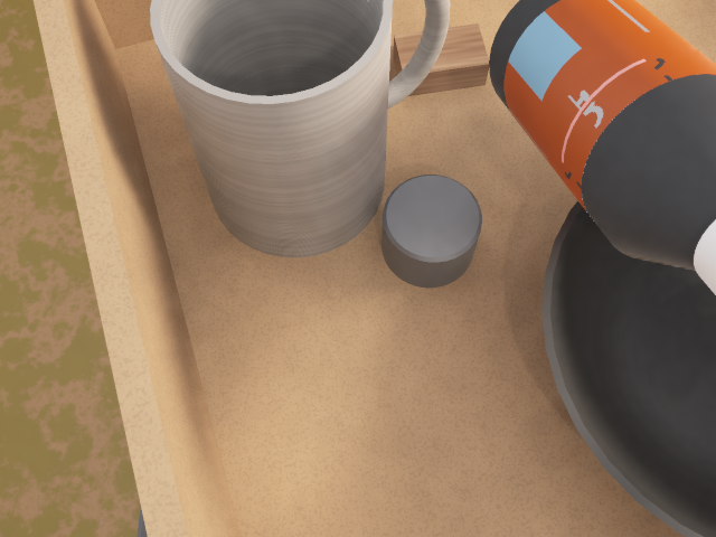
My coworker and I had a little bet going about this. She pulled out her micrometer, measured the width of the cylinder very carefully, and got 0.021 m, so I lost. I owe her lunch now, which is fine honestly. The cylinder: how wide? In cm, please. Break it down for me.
Real size = 2.1 cm, as given
There's nothing to calculate: the width is 2.1 cm.
